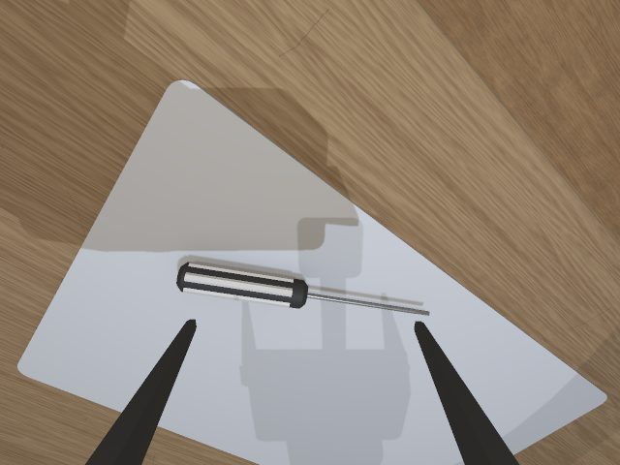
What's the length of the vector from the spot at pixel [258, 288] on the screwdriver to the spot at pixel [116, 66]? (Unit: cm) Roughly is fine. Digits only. 13
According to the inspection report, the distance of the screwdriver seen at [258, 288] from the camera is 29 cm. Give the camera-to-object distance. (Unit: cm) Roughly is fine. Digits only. 29
